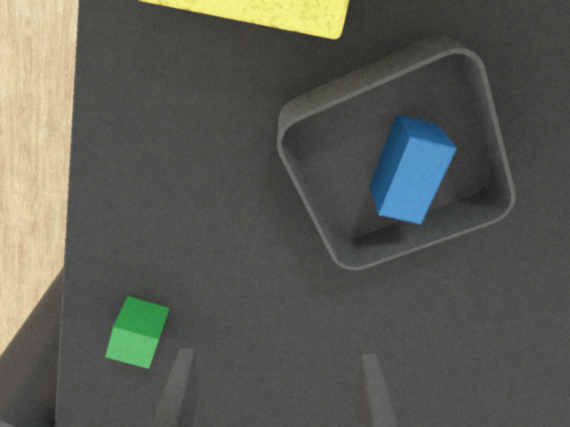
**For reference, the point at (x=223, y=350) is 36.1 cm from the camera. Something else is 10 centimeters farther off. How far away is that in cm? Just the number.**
46.1

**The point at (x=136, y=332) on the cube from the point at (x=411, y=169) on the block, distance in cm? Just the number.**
20.8

